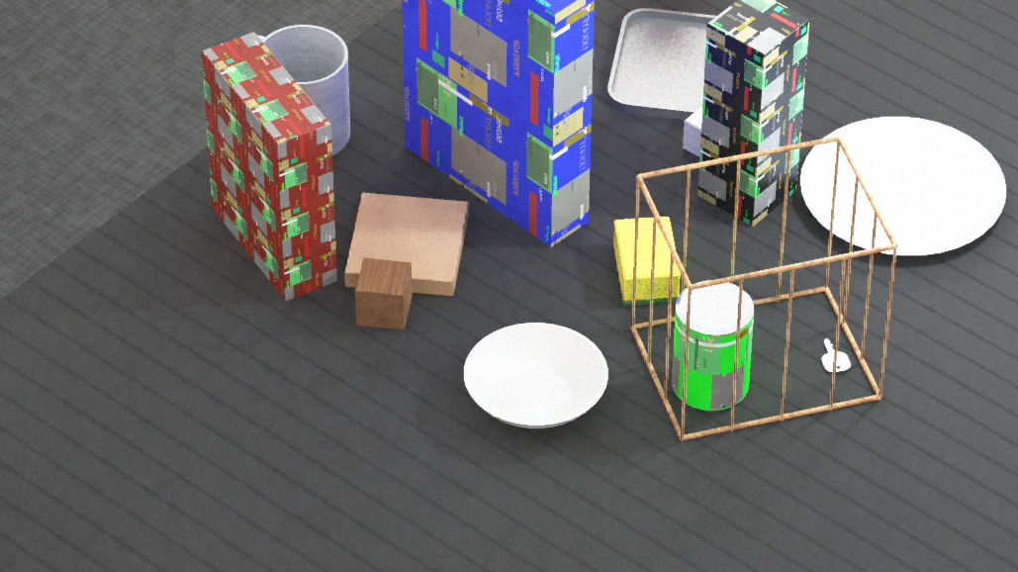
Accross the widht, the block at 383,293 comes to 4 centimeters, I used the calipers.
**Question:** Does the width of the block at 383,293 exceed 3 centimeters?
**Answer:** Yep.

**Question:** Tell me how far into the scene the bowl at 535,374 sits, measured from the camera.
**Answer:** 279 centimeters.

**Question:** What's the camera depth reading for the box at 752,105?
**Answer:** 283 centimeters.

